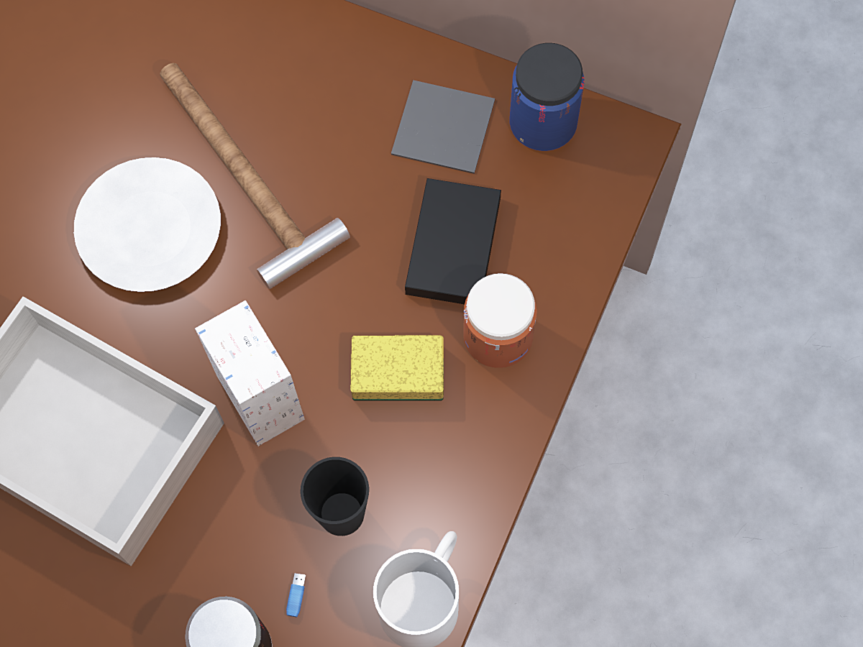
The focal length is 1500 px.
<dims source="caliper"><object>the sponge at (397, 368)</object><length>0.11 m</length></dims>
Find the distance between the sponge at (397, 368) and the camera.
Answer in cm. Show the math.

Actual span ~ 11.0 cm (your figure)
Edges: (351, 368), (443, 368)
Span in pixels = 443 - 351 = 92 px
Depth = focal length * actual span / span in pixels = 1500 * 11.0 / 92 = 179.3 cm
